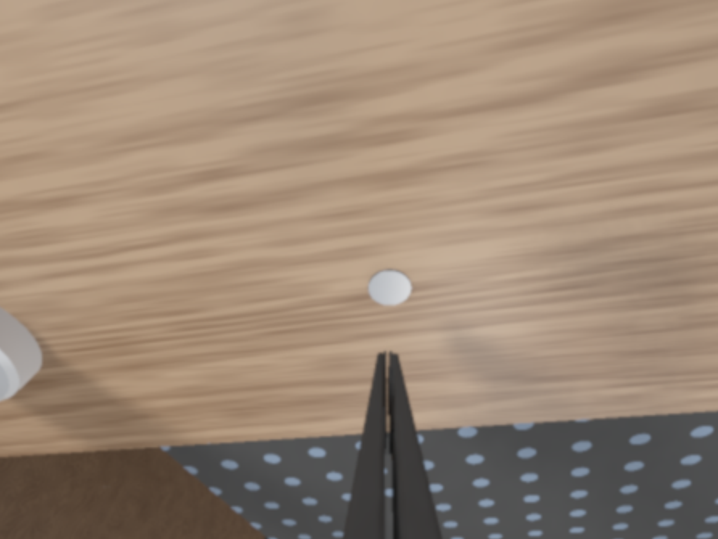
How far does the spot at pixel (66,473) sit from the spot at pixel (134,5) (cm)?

59.5

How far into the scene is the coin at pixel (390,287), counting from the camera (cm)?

17.9

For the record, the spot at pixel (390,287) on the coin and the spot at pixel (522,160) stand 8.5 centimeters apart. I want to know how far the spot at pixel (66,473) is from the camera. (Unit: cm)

47.5

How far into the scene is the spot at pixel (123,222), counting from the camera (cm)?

17.1

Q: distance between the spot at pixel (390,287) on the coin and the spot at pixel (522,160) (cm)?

8.5

